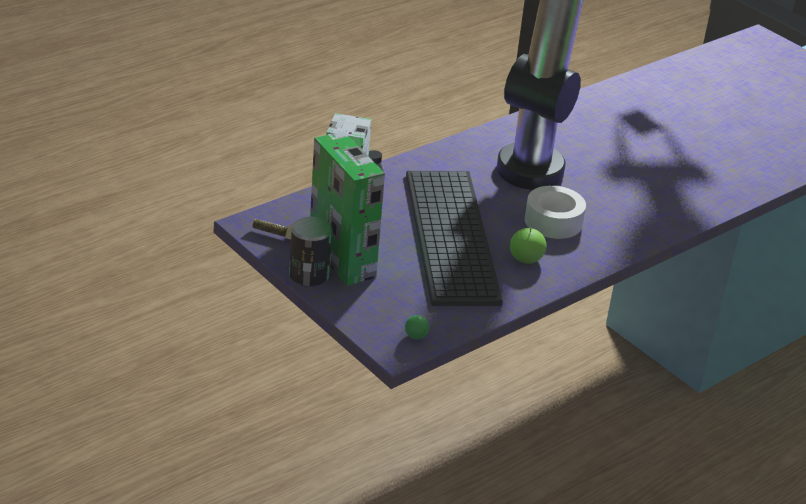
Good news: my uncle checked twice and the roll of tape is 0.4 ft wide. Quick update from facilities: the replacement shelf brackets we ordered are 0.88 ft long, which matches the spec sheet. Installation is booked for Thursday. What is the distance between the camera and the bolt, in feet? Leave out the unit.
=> 10.2
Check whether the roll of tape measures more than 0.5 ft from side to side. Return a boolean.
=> false
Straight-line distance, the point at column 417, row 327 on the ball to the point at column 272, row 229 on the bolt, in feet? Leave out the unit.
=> 1.4
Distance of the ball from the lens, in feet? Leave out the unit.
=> 9.4
